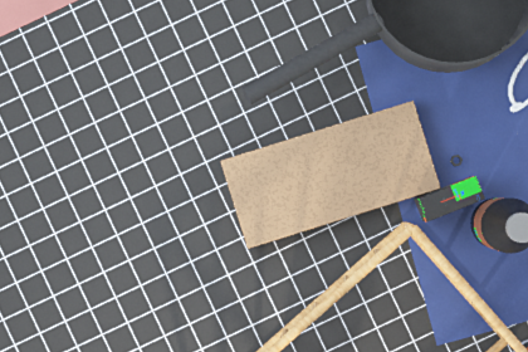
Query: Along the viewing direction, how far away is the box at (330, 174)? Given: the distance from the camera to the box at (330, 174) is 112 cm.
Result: 112 cm.
